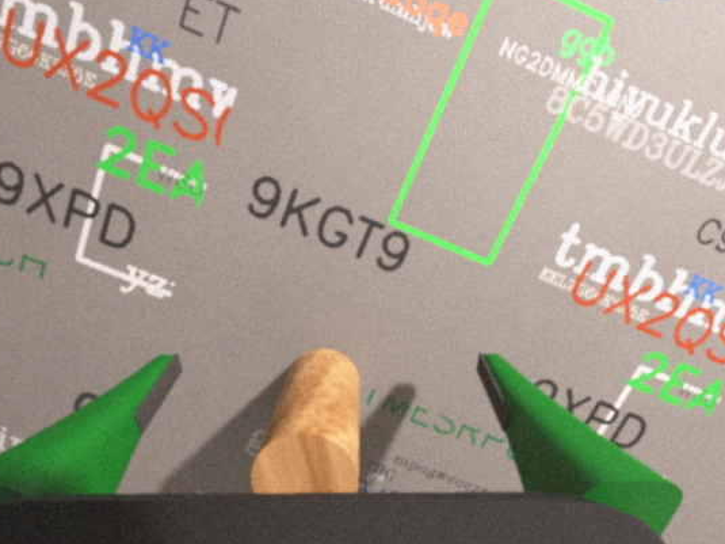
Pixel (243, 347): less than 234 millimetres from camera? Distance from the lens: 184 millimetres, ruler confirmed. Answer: yes
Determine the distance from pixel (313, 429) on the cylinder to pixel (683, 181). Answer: 194 millimetres
